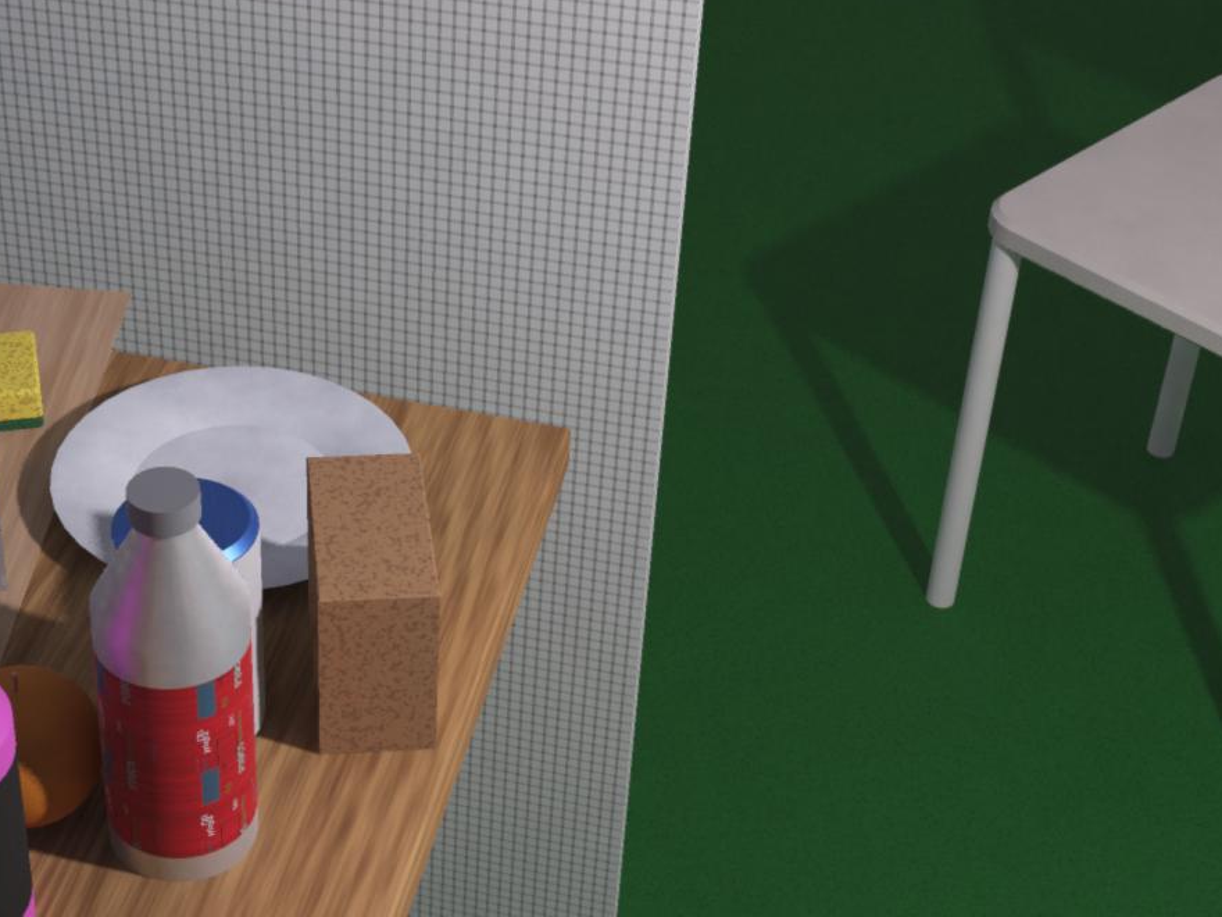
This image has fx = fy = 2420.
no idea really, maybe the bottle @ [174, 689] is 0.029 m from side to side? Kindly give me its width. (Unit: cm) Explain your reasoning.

Depth ≈ 100.7 cm
Edges: (96, 677), (252, 670)
Span in pixels = √((252 − 96)² + (677 − 670)²) = 156 px
True span = depth × span in pixels ÷ focal length = 100.7 × 156 ÷ 2420 = 6.5 cm
